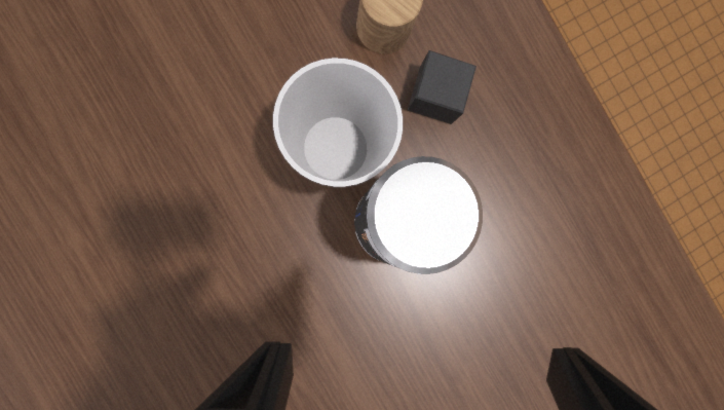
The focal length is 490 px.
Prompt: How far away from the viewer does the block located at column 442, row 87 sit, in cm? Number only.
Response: 36.3

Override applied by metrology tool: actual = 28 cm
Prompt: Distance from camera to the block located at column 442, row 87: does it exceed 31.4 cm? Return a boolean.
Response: false

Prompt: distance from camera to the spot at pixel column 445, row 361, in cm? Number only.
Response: 29.8

